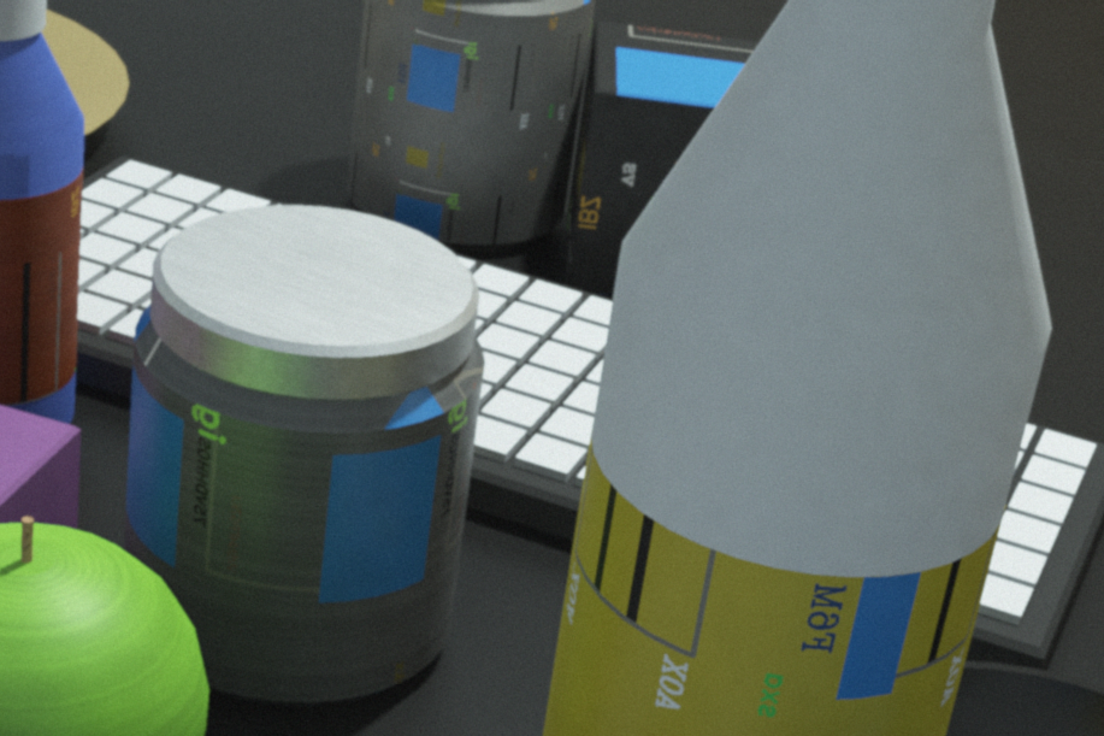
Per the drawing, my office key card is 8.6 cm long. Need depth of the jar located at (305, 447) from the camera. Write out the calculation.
Actual size ~ 12.5 cm
Edges: (280, 705), (321, 208)
Size in pixels = sqrt((321 - 280)**2 + (705 - 208)**2) = 499 px
Focal length ~ 2450 px
Depth = focal length * actual size / size in pixels = 2450 * 12.5 / 499 = 61.4 cm
